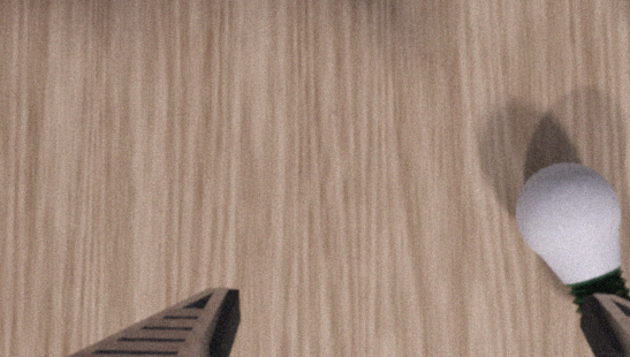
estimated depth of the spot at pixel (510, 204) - 0.221 m
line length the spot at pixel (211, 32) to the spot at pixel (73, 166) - 0.063 m
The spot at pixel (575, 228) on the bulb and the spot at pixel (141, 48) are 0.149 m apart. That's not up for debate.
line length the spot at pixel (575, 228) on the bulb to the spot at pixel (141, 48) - 0.149 m
